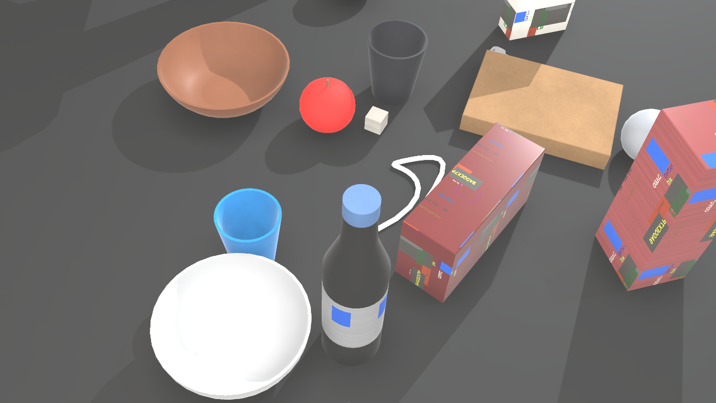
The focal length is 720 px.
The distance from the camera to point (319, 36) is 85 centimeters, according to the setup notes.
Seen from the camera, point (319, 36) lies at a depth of 85 centimeters.
